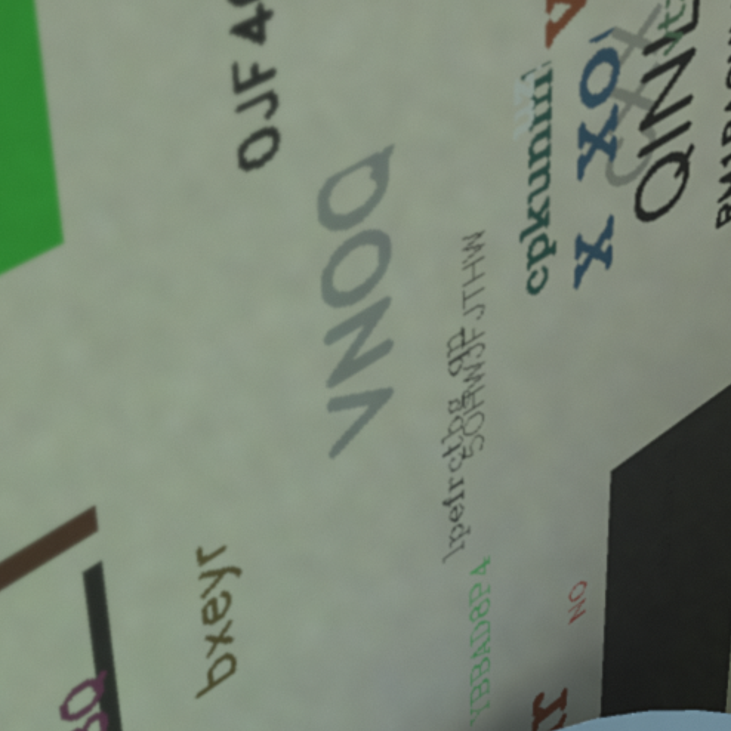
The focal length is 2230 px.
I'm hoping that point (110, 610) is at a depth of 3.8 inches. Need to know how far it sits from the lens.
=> Around 8.1 inches.
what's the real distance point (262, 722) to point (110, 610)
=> Around 1.2 inches.
